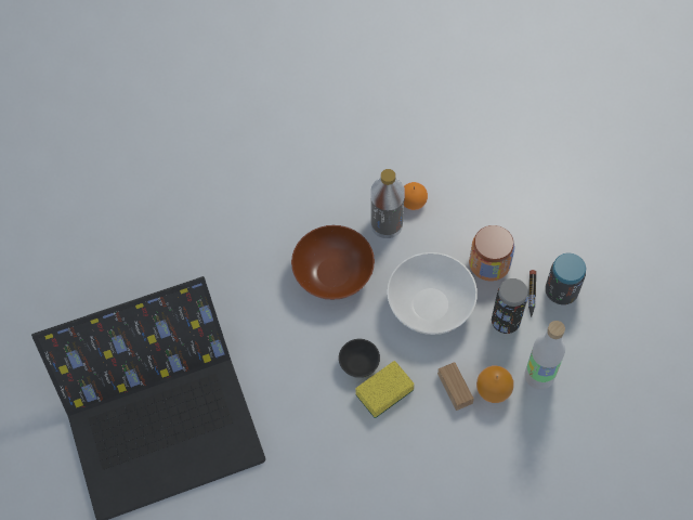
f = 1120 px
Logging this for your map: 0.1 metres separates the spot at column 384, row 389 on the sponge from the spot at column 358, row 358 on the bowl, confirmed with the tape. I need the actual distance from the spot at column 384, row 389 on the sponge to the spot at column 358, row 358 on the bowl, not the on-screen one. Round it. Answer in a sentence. The straight-line distance between the spot at column 384, row 389 on the sponge and the spot at column 358, row 358 on the bowl is 0.1 metres.
